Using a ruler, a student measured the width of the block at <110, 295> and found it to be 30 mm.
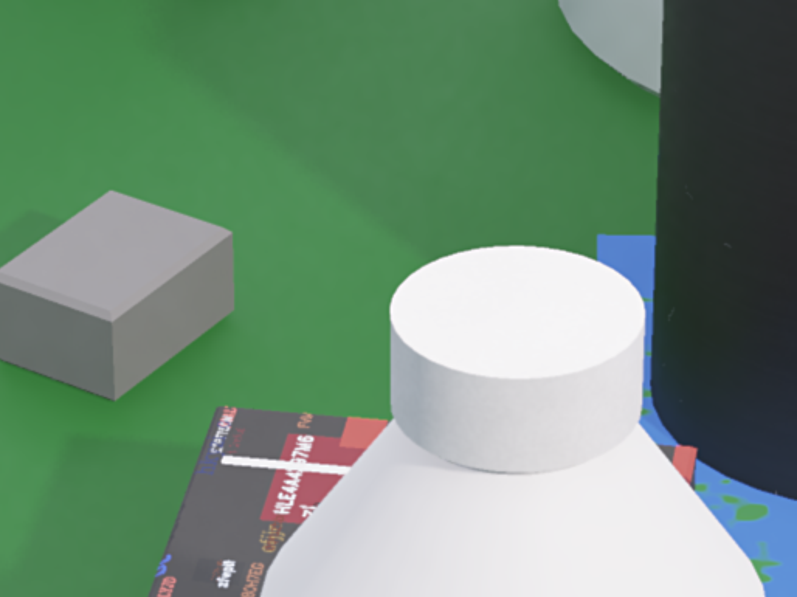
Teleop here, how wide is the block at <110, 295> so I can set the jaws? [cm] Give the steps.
Physical size: about 3.0 cm (your figure)
There's nothing to calculate: the width is 3.0 cm.
